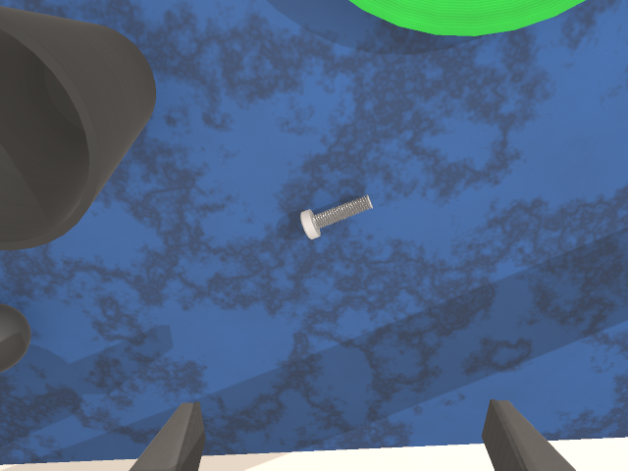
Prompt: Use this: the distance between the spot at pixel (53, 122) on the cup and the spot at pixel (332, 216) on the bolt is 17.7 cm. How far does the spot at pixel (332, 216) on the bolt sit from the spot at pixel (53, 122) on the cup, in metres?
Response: 0.177 metres

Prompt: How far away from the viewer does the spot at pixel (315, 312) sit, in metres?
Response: About 0.356 metres

